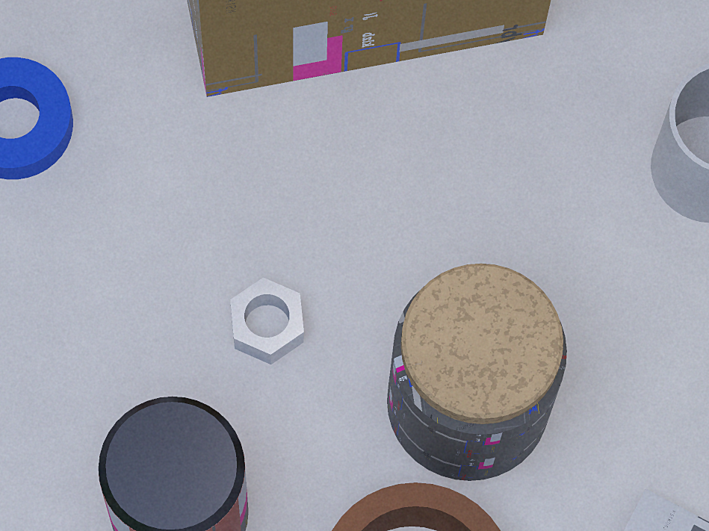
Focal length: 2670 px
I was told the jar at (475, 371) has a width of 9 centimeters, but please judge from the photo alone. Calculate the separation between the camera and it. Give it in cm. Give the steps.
True size: about 8.6 cm
Opposite edges: (393, 350), (556, 393)
Size in the image = sqrt((556 - 393)^2 + (393 - 350)^2) = 169 px
Depth = focal length * true size / size in the image = 2670 * 8.6 / 169 = 135.9 cm
